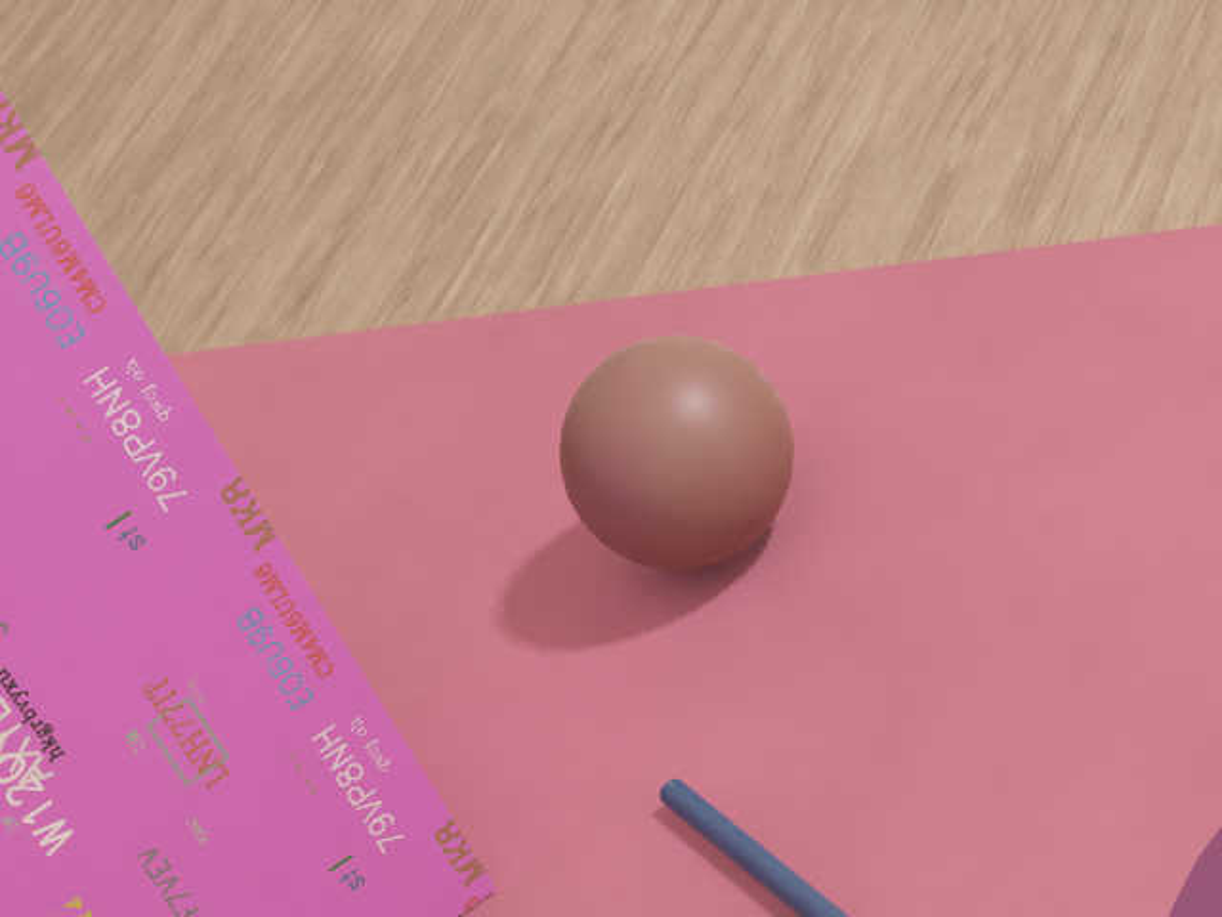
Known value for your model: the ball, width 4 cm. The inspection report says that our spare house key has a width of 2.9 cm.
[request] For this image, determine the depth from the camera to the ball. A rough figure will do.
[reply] 67 cm
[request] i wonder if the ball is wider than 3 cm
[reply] yes
